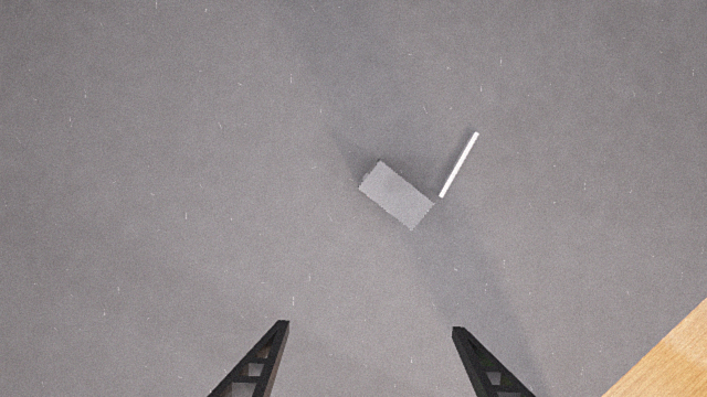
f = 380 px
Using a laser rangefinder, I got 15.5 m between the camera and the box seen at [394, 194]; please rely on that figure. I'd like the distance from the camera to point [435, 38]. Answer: Around 15.9 inches
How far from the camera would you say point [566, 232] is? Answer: Around 17.1 inches
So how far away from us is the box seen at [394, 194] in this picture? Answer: It looks closer to 15.5 inches, so I'd double-check that 15.5 m.
